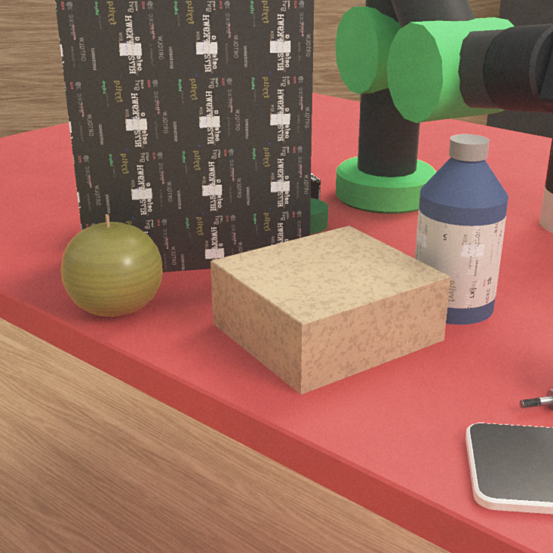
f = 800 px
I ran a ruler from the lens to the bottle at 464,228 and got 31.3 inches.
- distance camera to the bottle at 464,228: 31.3 inches.
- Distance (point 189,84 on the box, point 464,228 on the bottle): 13 inches.
